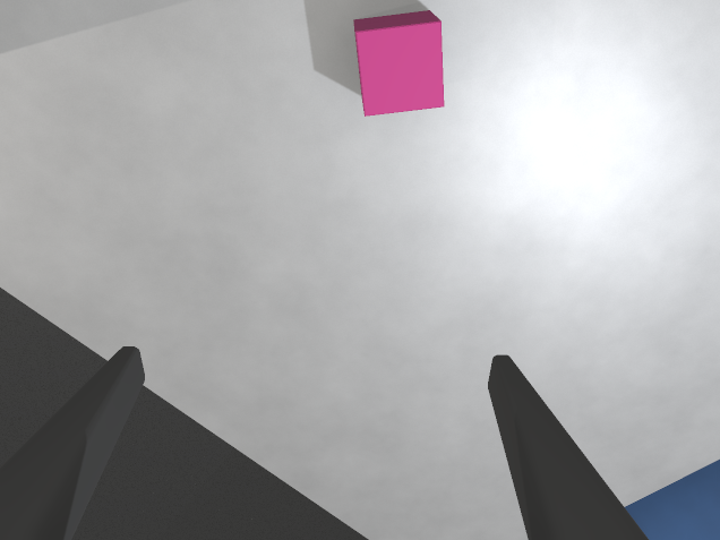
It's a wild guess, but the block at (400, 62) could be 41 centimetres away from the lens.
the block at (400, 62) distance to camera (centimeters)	31.4
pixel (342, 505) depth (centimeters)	57.1
